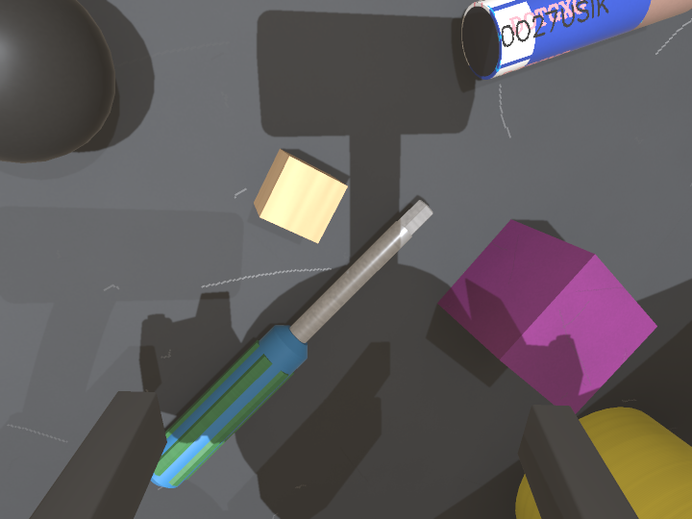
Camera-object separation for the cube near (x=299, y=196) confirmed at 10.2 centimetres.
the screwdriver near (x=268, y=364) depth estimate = 11.6 centimetres
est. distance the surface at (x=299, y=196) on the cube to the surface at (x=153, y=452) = 5.6 centimetres
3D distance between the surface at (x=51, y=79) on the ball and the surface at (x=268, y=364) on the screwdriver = 7.5 centimetres
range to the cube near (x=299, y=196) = 10.2 centimetres
